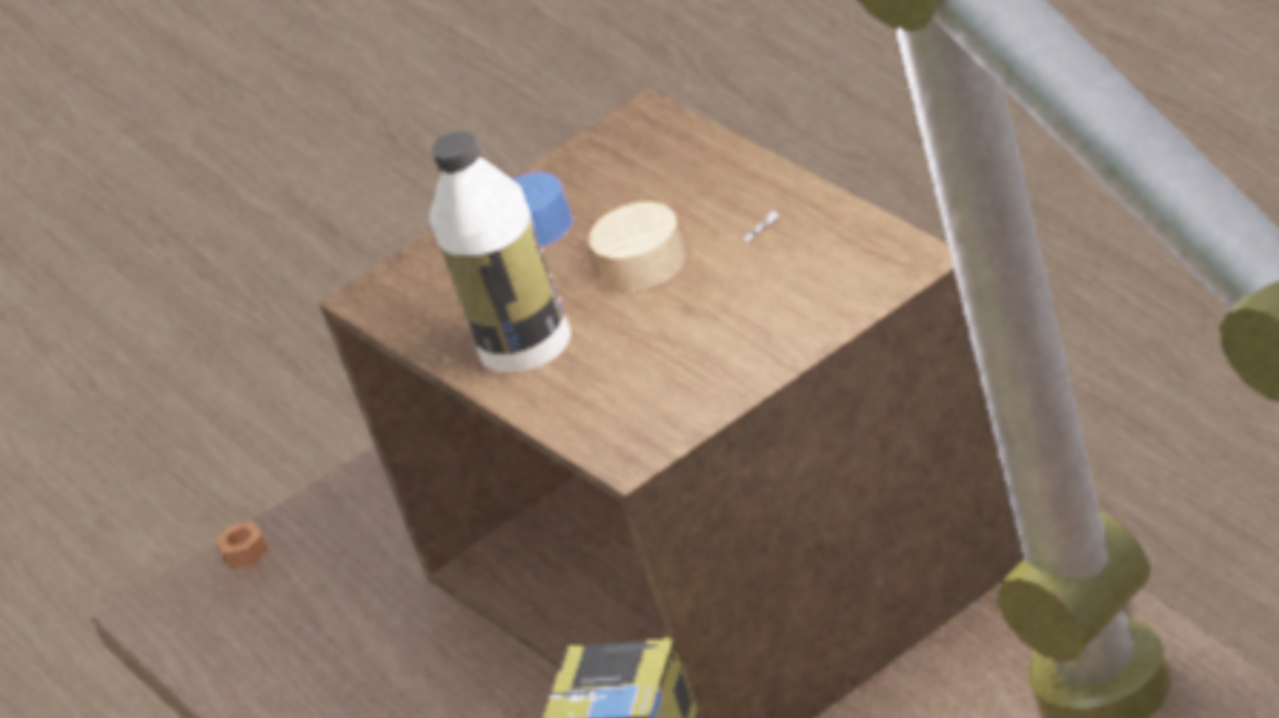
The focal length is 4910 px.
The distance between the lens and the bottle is 10.7 feet.
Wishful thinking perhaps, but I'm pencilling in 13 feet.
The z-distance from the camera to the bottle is 10.7 feet.
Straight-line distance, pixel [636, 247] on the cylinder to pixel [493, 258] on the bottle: 0.4 feet.
